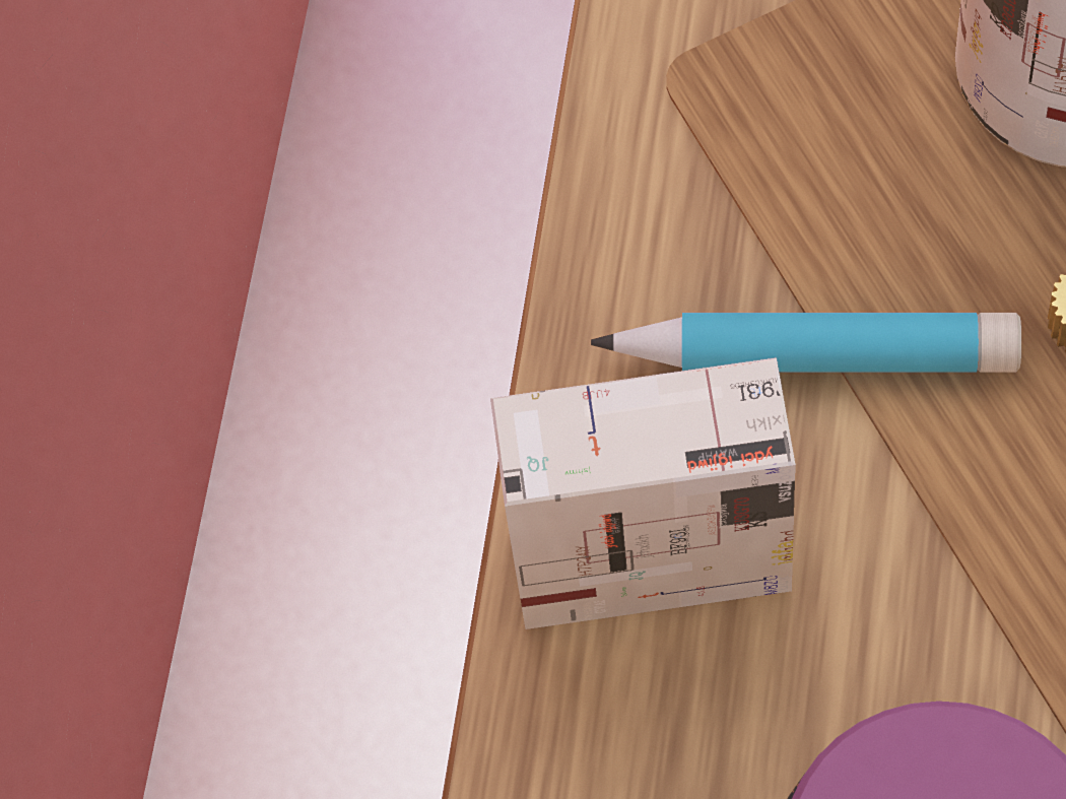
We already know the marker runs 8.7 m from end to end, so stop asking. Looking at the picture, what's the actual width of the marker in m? 0.016 m
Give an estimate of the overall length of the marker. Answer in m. I think there's been a mix-up: it looks like 0.122 m, not 8.7 m.
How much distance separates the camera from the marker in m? 0.923 m
